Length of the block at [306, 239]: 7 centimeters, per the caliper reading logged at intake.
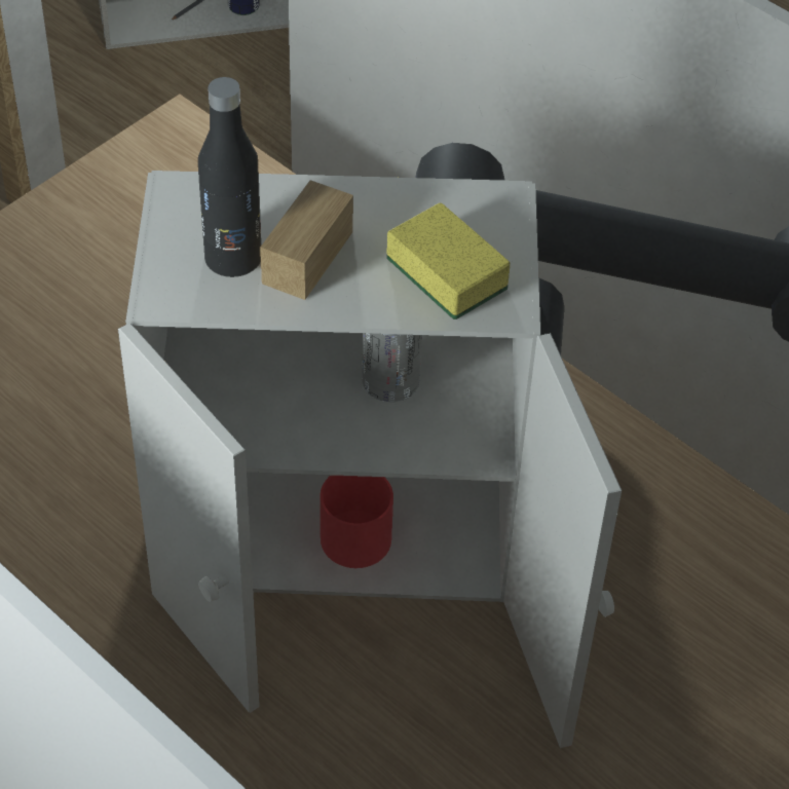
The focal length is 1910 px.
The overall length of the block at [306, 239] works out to 7 centimeters.
